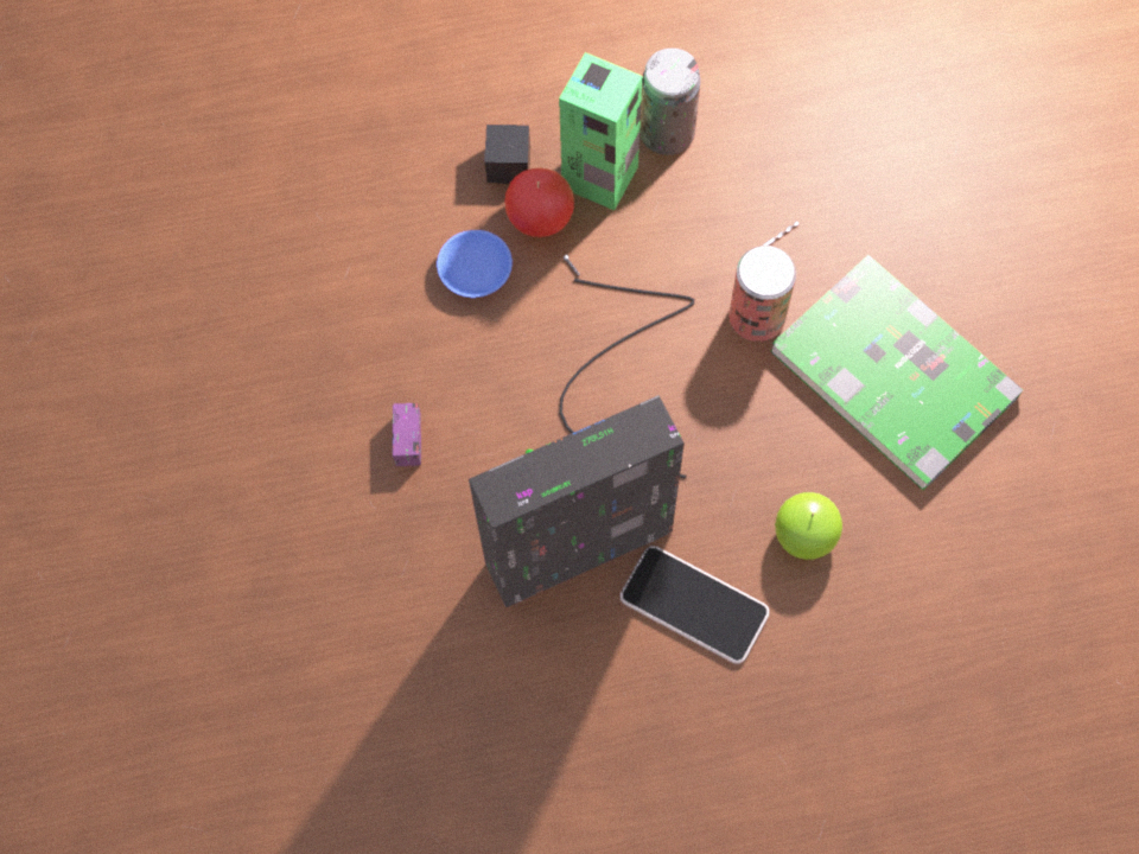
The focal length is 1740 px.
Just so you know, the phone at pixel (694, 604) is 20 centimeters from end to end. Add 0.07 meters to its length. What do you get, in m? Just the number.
0.27

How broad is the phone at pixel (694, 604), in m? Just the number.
0.09

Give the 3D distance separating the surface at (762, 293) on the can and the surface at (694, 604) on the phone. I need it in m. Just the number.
0.46

